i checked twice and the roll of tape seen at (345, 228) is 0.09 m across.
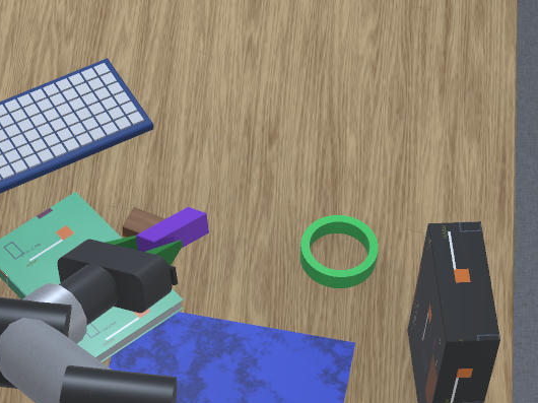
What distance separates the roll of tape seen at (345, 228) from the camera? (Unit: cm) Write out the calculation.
Physical span ≈ 9.0 cm (from the question)
Edges: (300, 246), (376, 257)
Span in pixels = √((376 - 300)² + (257 - 246)²) = 77 px
Focal length ≈ 2110 px
Depth = focal length · physical span / span in pixels = 2110 · 9.0 / 77 = 246.6 cm
